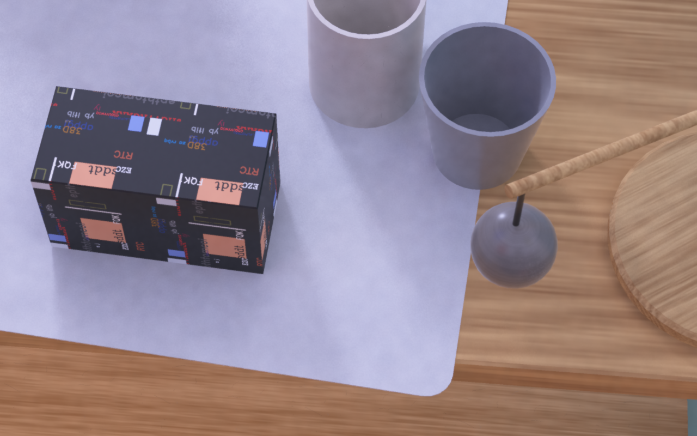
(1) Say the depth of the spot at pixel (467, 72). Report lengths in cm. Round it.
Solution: It's 100cm away.
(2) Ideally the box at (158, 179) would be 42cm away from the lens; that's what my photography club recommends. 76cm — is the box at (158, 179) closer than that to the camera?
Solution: No
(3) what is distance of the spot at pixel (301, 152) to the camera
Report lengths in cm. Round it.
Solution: Somewhere near 102cm.
